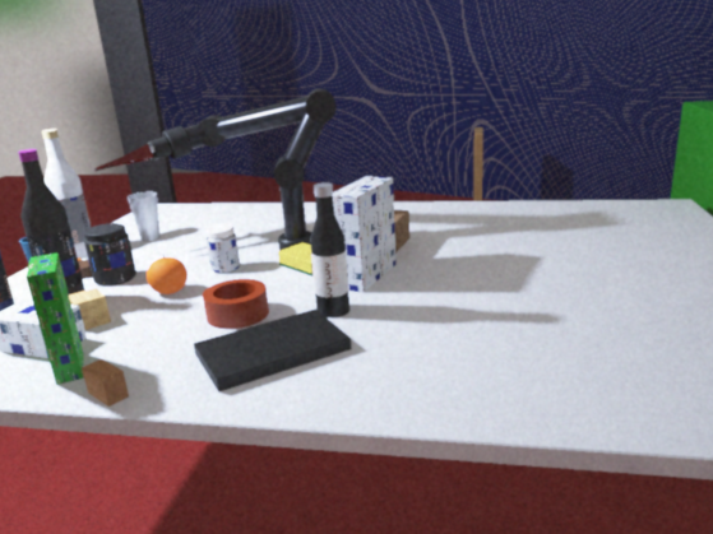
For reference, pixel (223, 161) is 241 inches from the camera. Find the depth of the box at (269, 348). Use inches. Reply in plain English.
37 inches from the camera.

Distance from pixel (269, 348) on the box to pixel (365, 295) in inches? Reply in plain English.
Straight line: 11 inches.

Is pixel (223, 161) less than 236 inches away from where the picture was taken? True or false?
false

